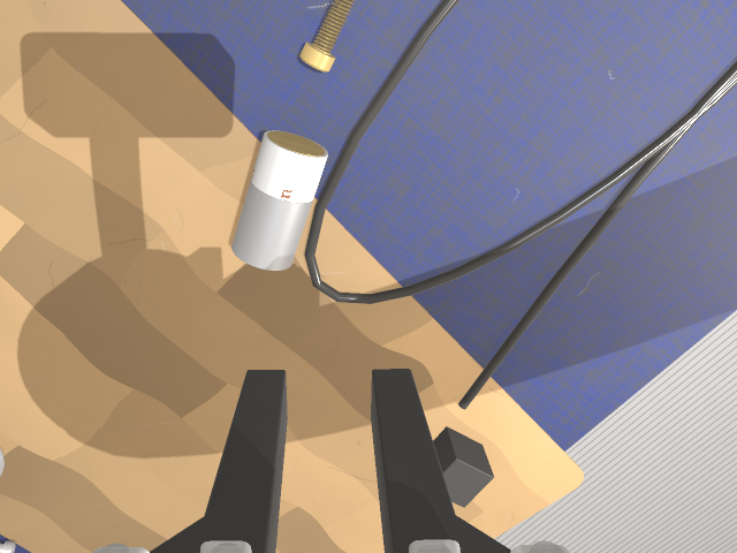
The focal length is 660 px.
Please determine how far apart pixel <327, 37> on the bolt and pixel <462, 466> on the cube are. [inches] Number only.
8.1
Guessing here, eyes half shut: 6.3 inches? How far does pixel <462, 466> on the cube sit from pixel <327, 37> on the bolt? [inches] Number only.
8.1
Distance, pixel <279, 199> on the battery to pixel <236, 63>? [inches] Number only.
2.2
